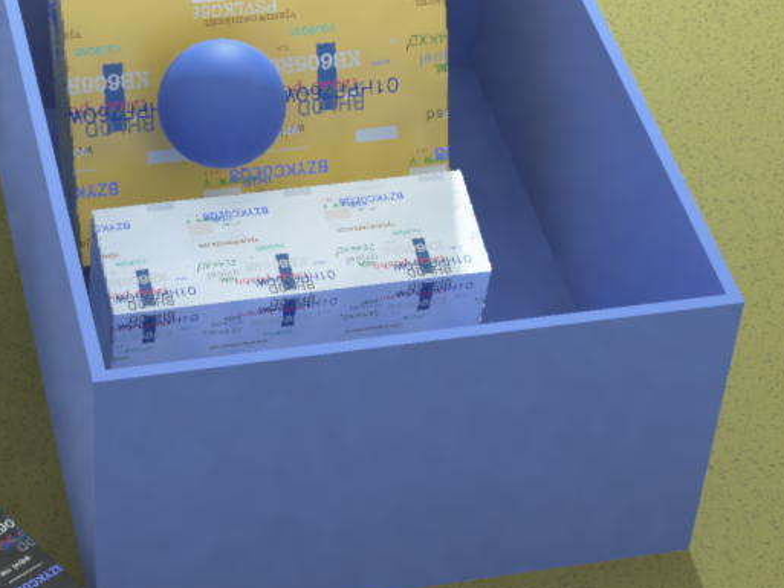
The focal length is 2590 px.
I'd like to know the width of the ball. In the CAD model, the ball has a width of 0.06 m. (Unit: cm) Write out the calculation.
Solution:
Real span ~ 6.0 cm (as stated)
No estimate is needed, so the answer is 6.0 cm.
